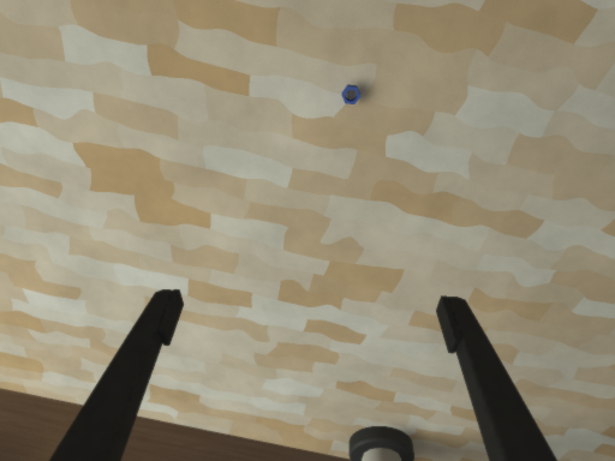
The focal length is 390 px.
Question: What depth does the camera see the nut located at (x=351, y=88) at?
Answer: That's 29.4 cm.

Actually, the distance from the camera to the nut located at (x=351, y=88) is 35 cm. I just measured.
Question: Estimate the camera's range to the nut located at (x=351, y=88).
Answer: The stated value is 35 cm.

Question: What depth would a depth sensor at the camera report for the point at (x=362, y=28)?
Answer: 33.1 cm.

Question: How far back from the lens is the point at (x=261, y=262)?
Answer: That's 47.5 cm.

